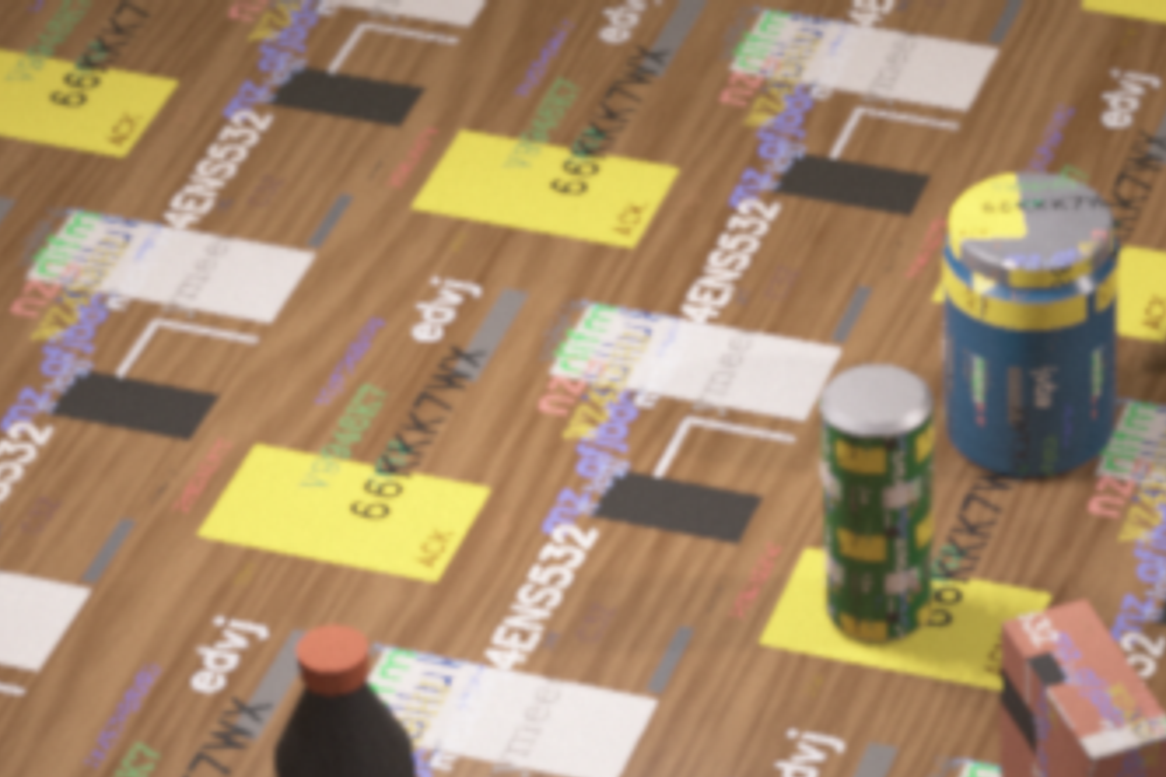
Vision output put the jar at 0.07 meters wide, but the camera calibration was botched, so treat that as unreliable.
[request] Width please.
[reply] 0.08 meters wide.
